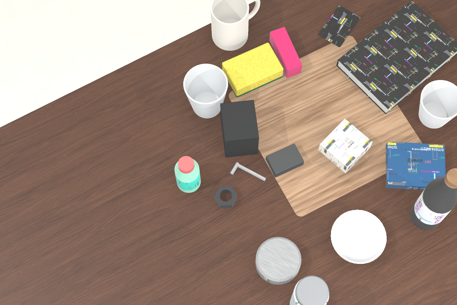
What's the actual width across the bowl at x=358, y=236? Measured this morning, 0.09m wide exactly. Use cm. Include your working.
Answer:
True size: about 9.0 cm (your figure)
No estimate is needed, so the answer is 9.0 cm.
